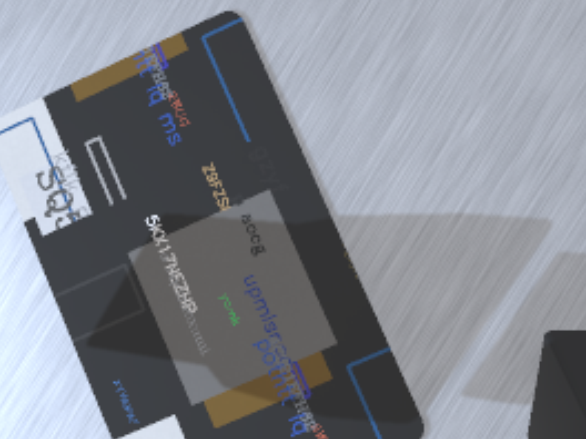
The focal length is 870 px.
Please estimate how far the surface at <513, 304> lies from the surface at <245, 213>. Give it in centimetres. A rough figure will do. Around 5 centimeters.
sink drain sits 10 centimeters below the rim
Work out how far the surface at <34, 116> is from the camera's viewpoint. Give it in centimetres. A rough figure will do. Estimated at 16 centimeters.
